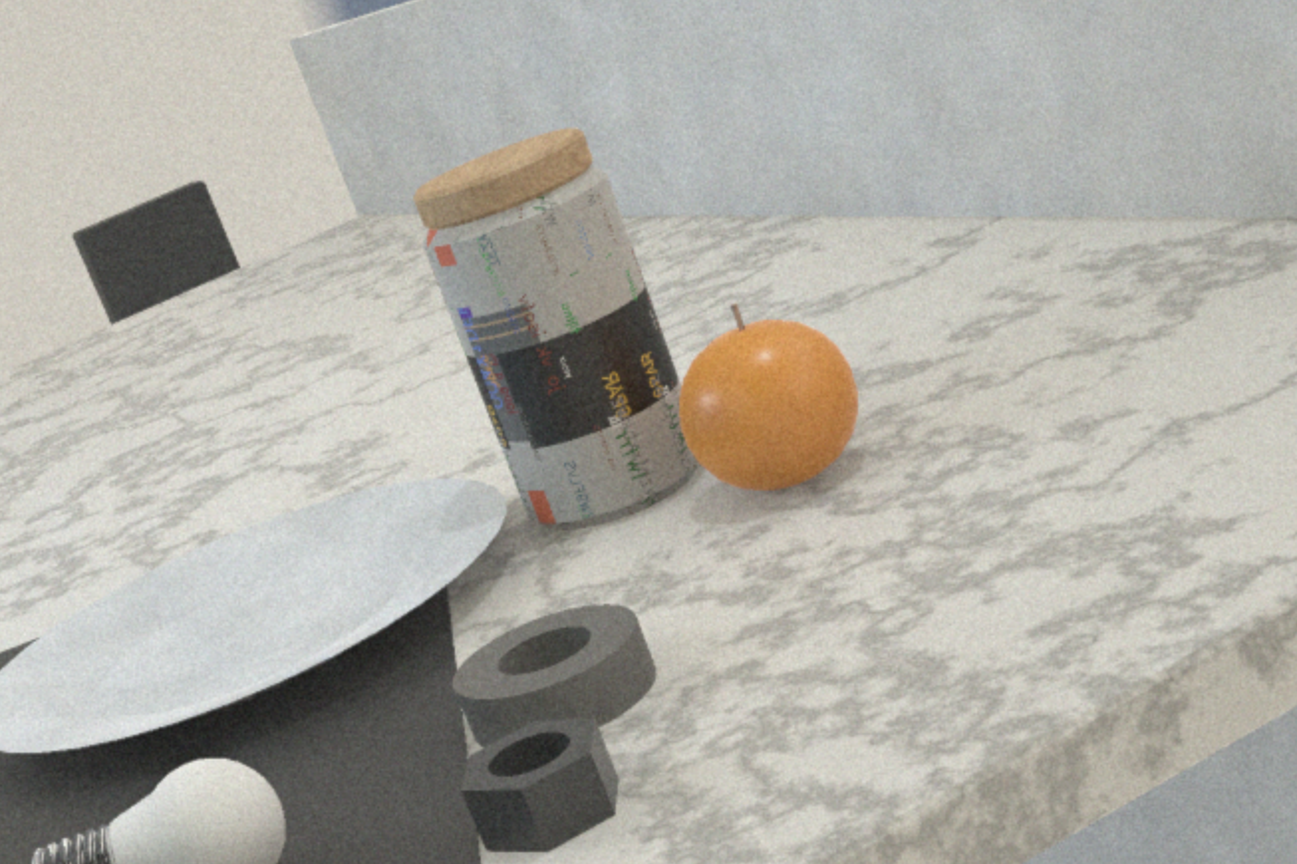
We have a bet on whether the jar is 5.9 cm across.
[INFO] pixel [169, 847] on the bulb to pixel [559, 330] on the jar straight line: 28.6 cm
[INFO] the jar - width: 7.5 cm
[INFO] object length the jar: 14.9 cm
